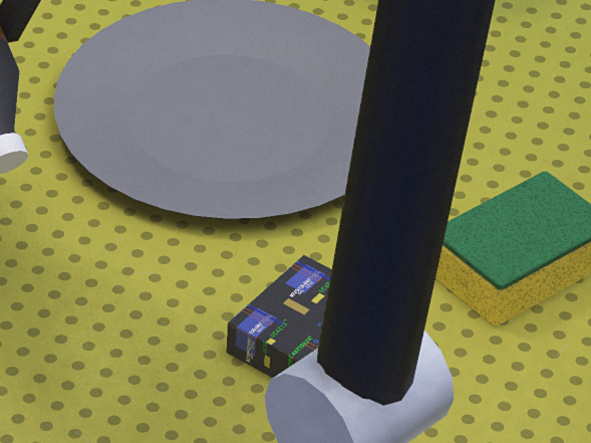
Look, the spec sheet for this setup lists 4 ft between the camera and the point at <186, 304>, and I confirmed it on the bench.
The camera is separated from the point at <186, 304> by 4 ft.
